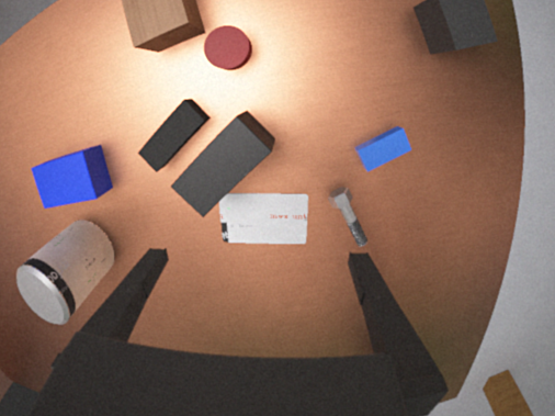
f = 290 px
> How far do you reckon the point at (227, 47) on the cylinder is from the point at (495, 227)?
34.6 cm
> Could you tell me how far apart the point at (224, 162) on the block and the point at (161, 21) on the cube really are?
12.1 cm
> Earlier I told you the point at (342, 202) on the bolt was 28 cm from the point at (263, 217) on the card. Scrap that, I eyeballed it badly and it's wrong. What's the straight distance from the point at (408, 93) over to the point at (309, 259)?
19.3 cm
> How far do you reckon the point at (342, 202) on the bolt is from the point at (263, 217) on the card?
7.9 cm
